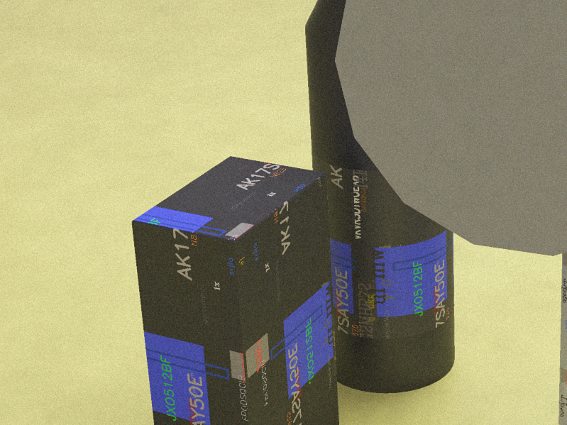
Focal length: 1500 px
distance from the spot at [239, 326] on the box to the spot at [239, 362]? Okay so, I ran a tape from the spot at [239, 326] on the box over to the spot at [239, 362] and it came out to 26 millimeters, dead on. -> 26 millimeters
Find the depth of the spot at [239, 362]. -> roughly 908 millimeters
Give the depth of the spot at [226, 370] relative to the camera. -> roughly 916 millimeters
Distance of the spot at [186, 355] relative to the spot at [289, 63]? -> roughly 868 millimeters
